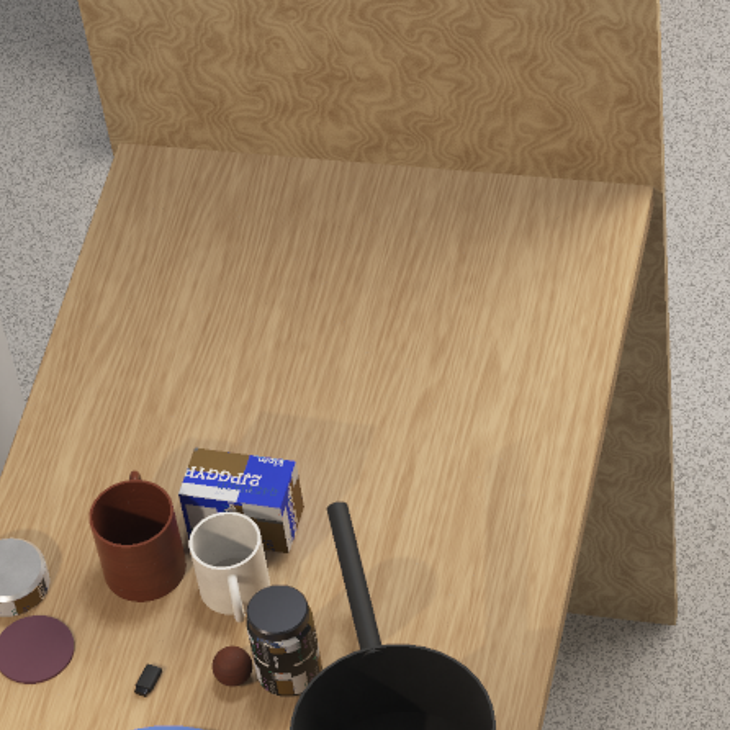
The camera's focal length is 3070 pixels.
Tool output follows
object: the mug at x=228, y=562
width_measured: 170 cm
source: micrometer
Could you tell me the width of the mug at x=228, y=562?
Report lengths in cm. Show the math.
170 cm can't be right, so I'll go by the picture.
Depth ≈ 317.8 cm
Opposite edges: (197, 575), (264, 559)
Apparent size = sqrt((264 - 197)^2 + (575 - 559)^2) = 69 px
Physical size = depth * apparent size / focal length = 317.8 * 69 / 3070 = 7.1 cm
